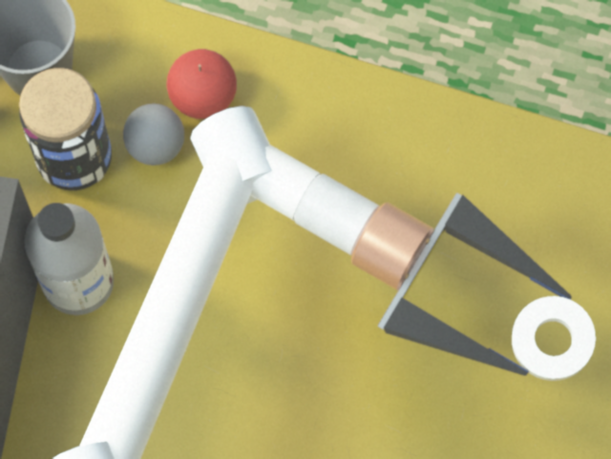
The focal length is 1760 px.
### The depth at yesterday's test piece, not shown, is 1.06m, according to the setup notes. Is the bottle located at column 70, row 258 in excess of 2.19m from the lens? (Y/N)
N

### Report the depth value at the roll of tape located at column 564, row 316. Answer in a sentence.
The camera sees the roll of tape located at column 564, row 316 at a depth of 1.45m.

